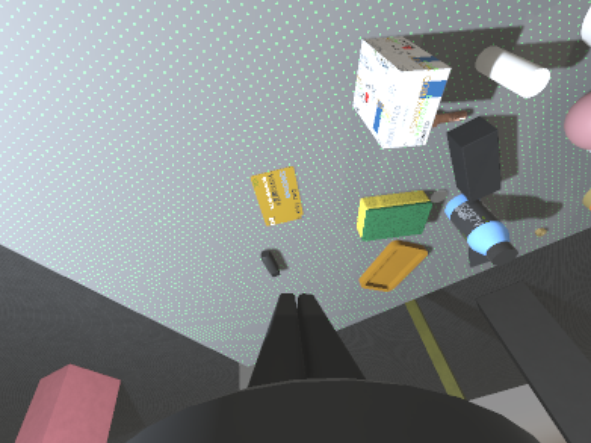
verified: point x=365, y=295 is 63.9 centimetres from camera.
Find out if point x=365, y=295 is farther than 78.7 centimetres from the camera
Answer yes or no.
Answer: No.
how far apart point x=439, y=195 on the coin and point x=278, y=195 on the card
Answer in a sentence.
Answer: I get 23.6 centimetres.
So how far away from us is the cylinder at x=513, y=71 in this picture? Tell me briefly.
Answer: 32 centimetres.
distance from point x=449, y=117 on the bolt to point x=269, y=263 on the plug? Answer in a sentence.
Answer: It comes to 30.8 centimetres.
